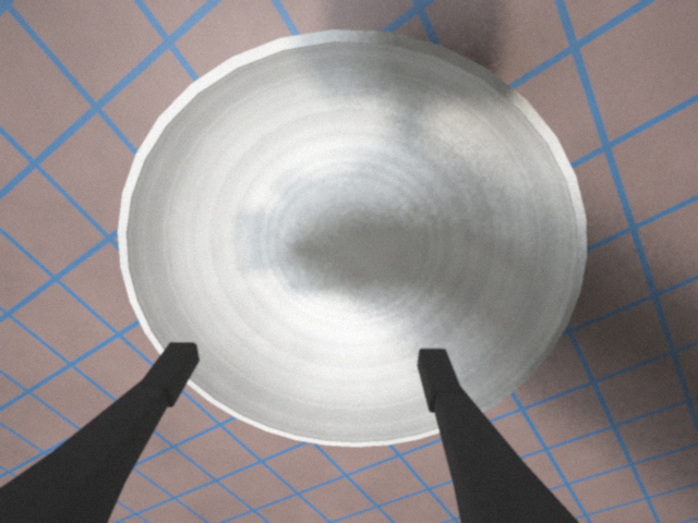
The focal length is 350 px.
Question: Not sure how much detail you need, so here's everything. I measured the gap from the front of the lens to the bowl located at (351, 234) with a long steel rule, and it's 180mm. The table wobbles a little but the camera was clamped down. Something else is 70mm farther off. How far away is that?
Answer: 250mm

